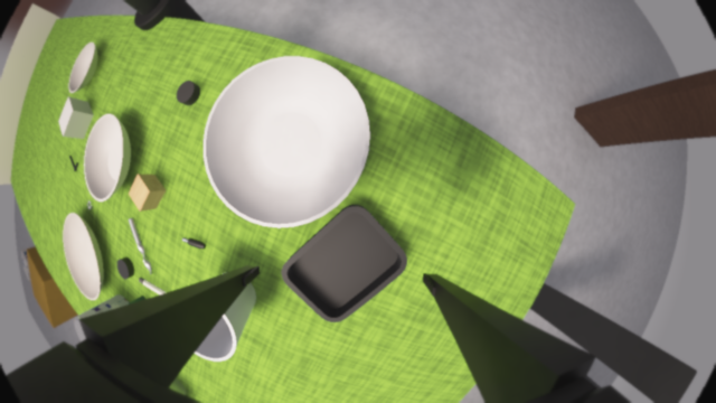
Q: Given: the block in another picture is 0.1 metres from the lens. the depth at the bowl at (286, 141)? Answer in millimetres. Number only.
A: 243
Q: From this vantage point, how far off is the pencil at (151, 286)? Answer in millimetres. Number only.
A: 248
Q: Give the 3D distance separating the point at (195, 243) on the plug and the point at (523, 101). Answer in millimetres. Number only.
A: 1403
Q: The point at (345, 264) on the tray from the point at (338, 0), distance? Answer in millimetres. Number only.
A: 1267
